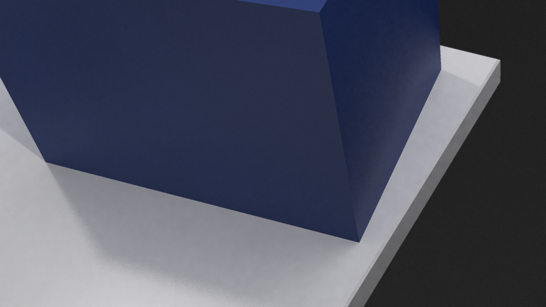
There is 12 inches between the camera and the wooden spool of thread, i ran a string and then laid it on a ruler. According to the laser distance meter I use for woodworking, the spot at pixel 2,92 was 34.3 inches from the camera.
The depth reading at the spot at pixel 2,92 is 34.3 inches.
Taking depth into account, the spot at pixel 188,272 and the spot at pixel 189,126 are 4.5 inches apart.
